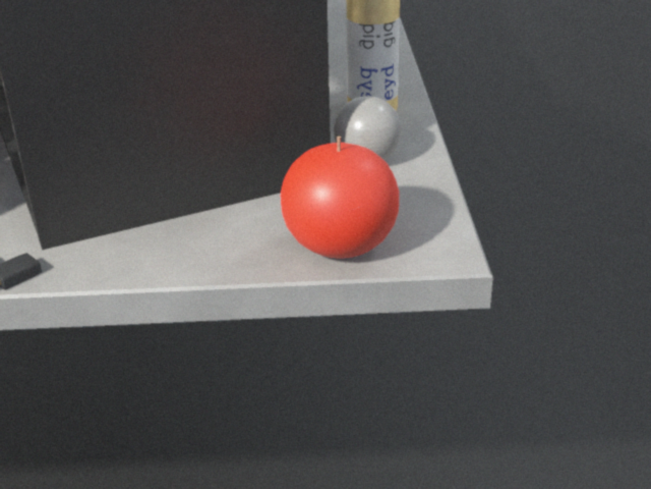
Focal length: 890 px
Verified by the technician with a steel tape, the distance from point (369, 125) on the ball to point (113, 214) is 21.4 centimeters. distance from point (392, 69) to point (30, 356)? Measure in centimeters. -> 98.7
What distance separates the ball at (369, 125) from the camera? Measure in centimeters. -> 71.8
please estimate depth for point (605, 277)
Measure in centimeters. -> 170.1
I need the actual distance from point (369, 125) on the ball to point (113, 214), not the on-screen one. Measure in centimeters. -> 21.4
